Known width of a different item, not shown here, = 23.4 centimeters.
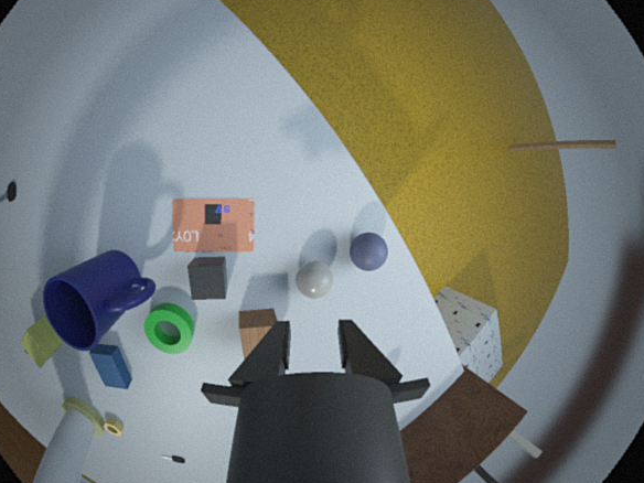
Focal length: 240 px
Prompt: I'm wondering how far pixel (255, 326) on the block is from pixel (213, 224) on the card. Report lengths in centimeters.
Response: Approximately 10.9 centimeters.

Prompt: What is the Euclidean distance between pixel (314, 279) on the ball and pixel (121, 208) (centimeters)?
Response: Approximately 21.7 centimeters.

